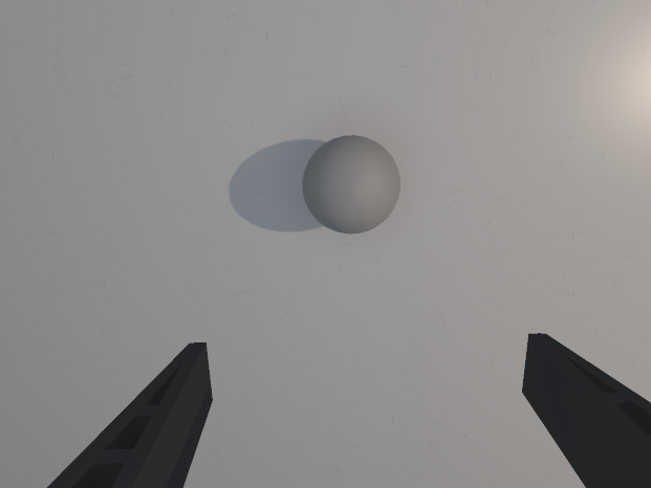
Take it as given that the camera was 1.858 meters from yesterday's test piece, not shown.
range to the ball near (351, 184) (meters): 0.272
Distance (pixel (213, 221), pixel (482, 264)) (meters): 0.211
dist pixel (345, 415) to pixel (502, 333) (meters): 0.149
